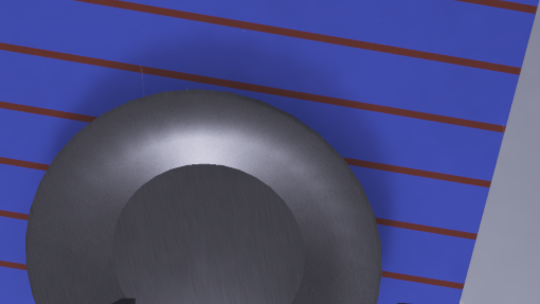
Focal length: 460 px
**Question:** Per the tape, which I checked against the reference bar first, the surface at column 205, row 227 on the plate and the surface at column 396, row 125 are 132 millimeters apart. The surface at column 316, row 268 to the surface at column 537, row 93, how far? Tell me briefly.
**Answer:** It comes to 798 millimeters.

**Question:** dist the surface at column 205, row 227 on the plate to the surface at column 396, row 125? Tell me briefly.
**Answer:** The answer is 132 millimeters.

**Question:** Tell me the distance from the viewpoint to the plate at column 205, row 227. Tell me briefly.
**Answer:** 288 millimeters.

